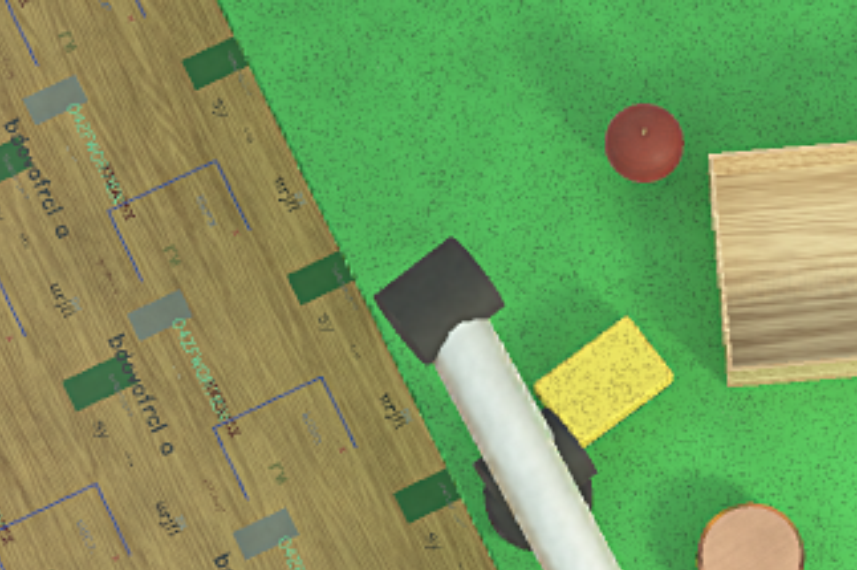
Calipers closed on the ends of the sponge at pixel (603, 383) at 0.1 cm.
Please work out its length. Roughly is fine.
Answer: That 0.1 cm doesn't fit this picture. I'd estimate 0.1 metres.
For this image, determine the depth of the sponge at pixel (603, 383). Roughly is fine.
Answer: 3.7 metres
